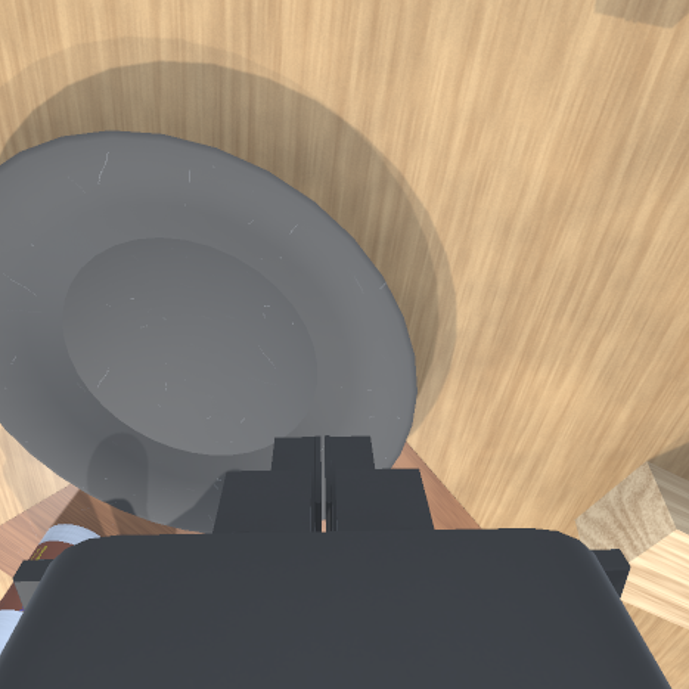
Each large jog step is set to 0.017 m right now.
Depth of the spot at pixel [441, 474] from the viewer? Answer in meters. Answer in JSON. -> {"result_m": 0.333}
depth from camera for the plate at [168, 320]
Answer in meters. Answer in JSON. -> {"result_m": 0.29}
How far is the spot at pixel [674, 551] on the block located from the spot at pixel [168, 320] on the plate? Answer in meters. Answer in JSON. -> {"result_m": 0.28}
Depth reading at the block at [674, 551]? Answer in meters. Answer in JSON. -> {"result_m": 0.278}
